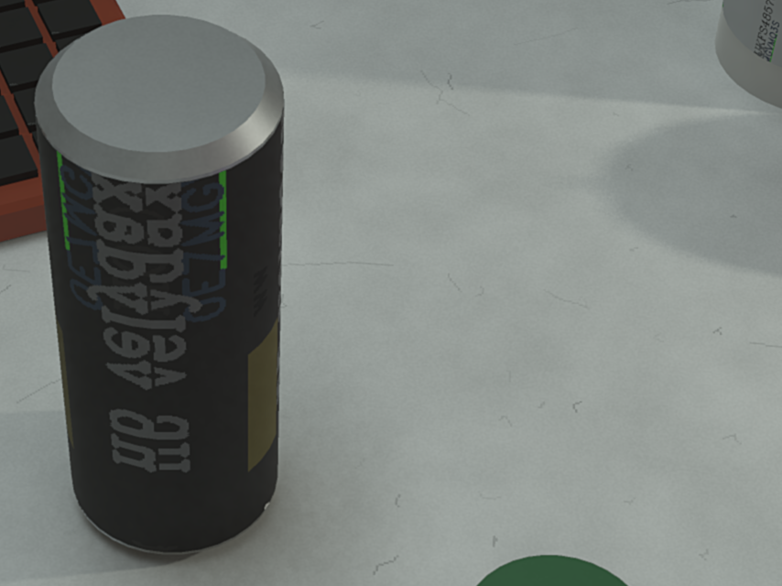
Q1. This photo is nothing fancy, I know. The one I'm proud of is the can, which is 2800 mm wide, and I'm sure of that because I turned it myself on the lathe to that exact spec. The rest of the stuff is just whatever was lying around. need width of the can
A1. It looks closer to 51 mm, so I'd double-check that 2800 mm.

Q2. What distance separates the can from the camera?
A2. Approximately 439 mm.

